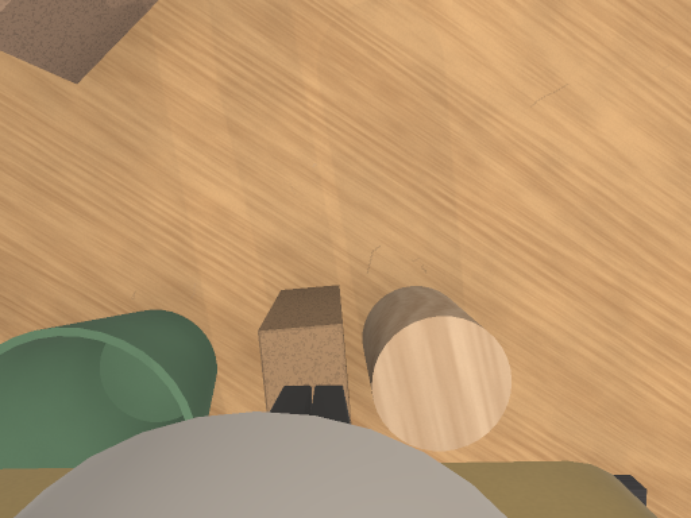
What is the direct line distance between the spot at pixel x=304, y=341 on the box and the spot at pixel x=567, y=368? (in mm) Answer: About 160 mm
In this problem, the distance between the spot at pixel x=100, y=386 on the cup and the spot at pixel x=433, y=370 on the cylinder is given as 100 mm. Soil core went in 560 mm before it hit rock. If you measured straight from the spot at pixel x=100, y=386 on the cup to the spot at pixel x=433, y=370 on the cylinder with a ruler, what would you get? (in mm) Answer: 100 mm
